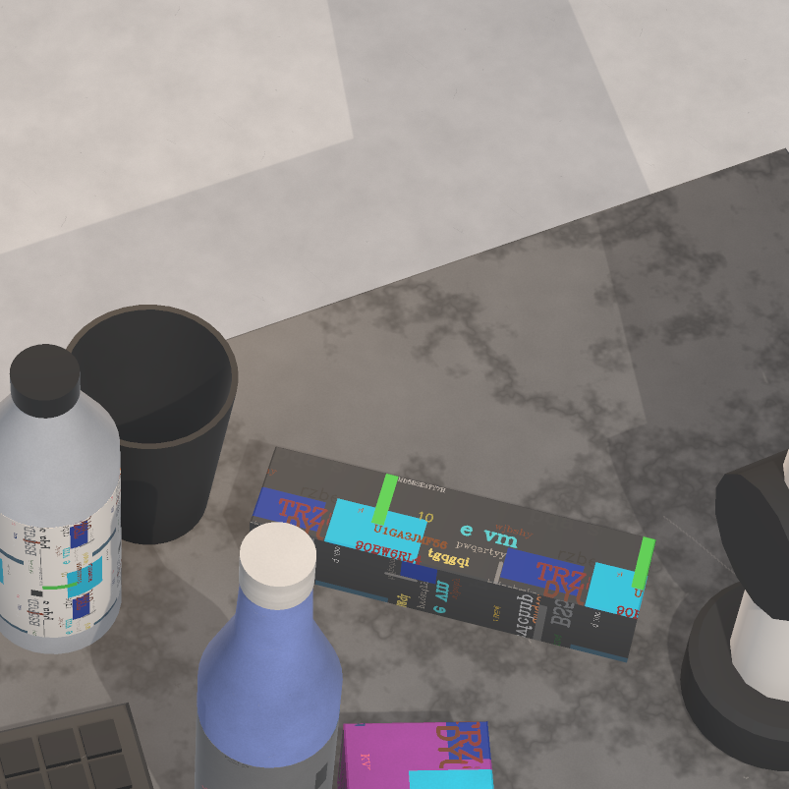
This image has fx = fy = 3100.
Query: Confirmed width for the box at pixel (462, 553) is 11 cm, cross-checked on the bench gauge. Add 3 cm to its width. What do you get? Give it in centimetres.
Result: That would be 14 cm.
